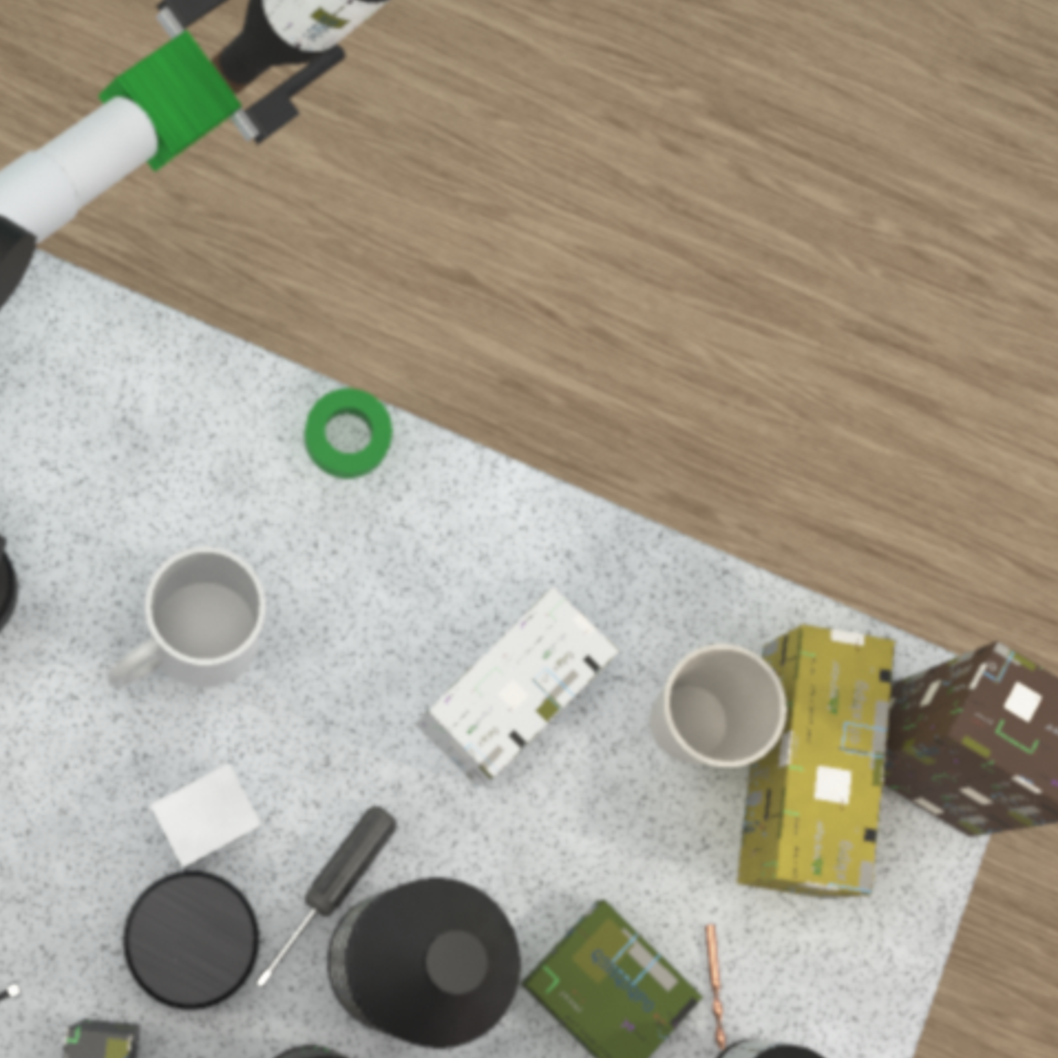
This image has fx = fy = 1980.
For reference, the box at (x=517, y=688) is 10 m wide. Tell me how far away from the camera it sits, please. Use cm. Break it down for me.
10 m can't be right, so I'll go by the picture.
Real size ≈ 5.7 cm
Opposite edges: (484, 655), (549, 721)
Apparent size = √((549 − 484)² + (721 − 655)²) = 93 px
Depth = focal length × real size ÷ apparent size = 1980 × 5.7 ÷ 93 = 121.4 cm
